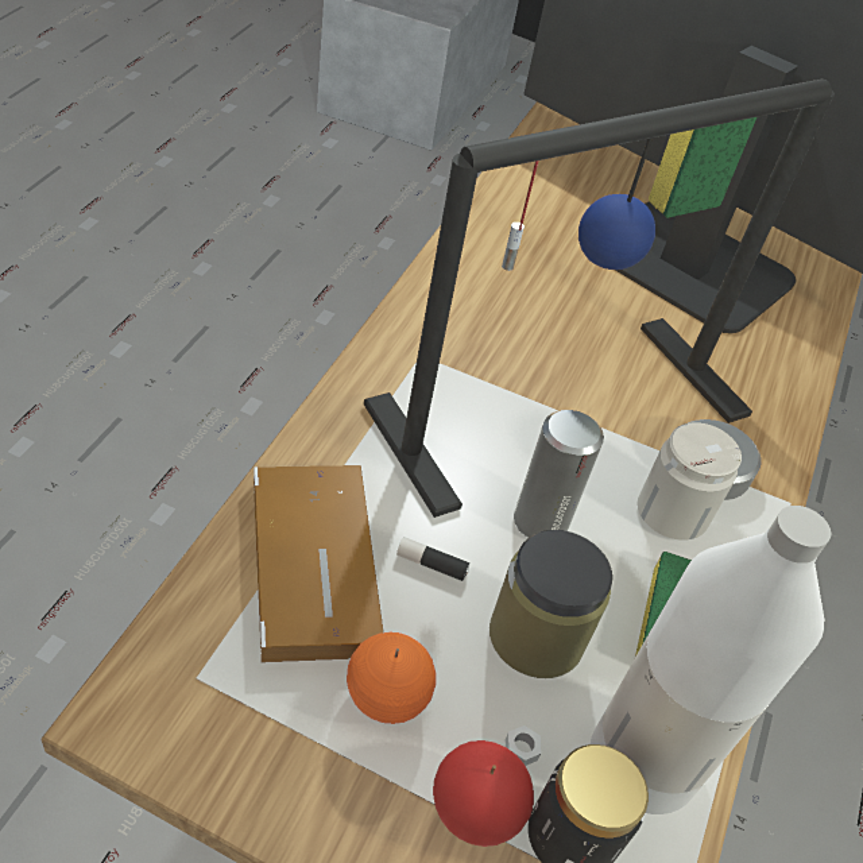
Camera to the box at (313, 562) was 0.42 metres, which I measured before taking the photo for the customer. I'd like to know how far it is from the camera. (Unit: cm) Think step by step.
Distance: about 42.0 cm (given)
No estimate is needed, so the answer is 42.0 cm.
